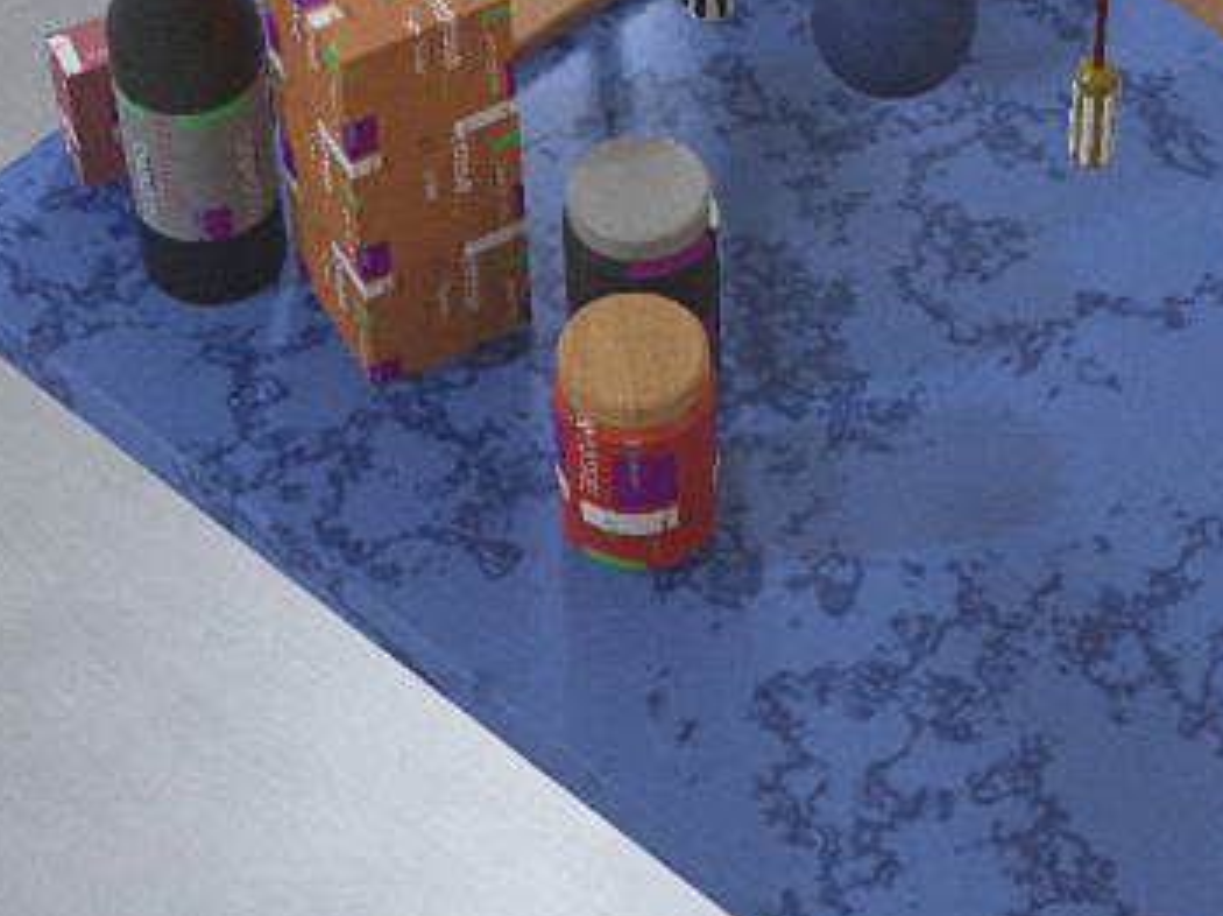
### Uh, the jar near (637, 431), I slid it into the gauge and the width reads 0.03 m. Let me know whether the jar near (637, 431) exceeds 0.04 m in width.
nope

